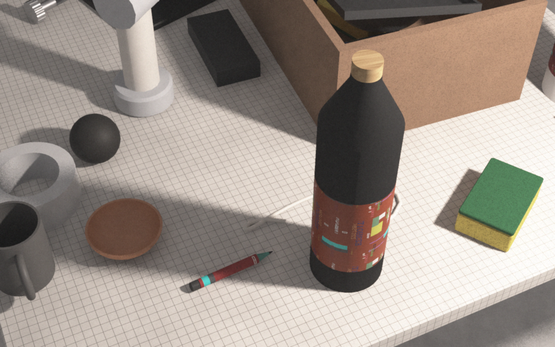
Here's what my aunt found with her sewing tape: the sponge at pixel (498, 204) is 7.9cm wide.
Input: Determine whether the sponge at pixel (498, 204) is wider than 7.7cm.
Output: yes
